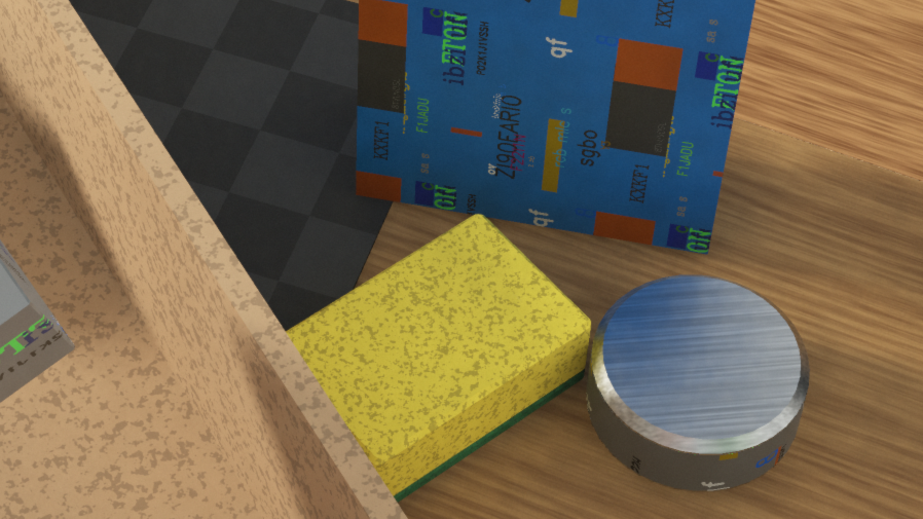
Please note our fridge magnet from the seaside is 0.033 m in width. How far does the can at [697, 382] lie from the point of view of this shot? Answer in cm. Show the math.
Real span ≈ 8.3 cm
Endpoints: (589, 367), (804, 398)
Apparent span = sqrt((804 - 589)^2 + (398 - 367)^2) = 217 px
Focal length ≈ 2610 px
Depth = focal length * real span / apparent span = 2610 * 8.3 / 217 = 99.8 cm
